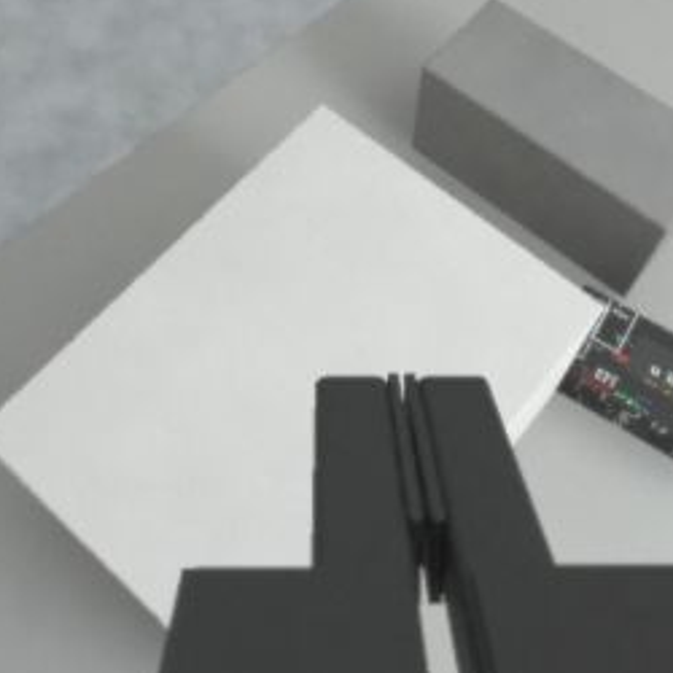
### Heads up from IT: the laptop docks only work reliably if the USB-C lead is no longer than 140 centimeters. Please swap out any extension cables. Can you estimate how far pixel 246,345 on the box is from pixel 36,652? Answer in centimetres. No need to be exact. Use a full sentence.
As the crow flies, pixel 246,345 on the box to pixel 36,652 is 14 centimeters.

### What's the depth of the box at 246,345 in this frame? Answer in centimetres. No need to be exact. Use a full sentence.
The box at 246,345 is at a depth of 31 centimeters.

